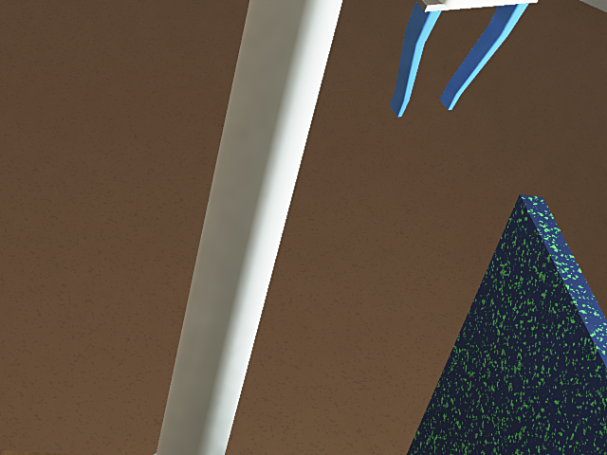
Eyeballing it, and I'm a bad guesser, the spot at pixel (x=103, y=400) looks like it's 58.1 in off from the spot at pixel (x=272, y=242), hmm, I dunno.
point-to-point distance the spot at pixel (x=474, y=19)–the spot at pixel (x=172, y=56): 35.4 in
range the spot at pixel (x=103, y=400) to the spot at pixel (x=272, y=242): 54.7 in
